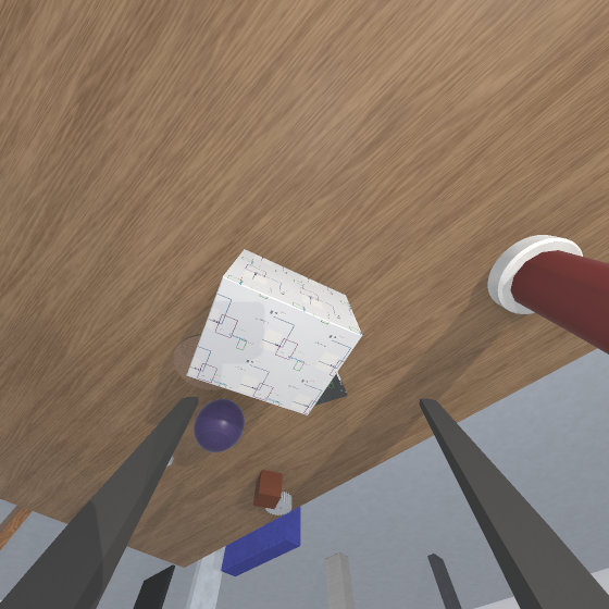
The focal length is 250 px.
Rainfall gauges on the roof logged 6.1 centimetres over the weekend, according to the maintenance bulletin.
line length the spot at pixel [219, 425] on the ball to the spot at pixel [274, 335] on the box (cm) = 17.9
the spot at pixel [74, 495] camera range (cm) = 47
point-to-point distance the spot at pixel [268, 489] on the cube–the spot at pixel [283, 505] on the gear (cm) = 8
